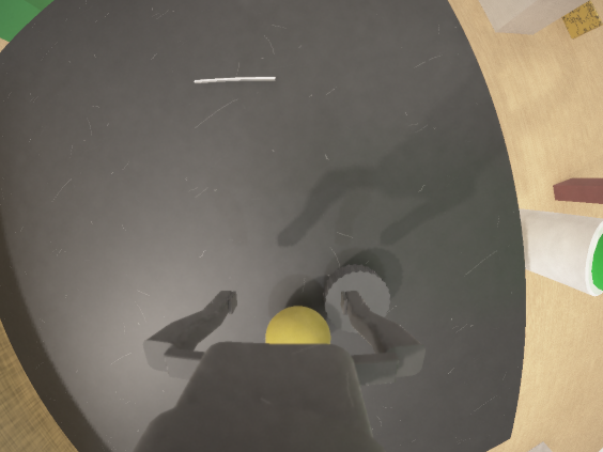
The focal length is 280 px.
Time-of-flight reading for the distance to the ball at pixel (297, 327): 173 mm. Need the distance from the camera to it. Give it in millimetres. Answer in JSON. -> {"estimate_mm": 173}
